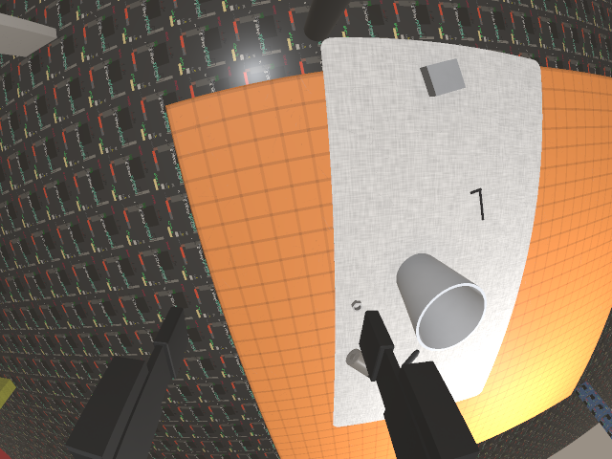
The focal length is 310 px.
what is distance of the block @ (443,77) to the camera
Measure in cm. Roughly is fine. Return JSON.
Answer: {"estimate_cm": 28}
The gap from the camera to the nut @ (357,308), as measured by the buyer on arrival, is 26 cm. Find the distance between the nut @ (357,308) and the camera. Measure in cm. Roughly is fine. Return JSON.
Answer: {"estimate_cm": 26}
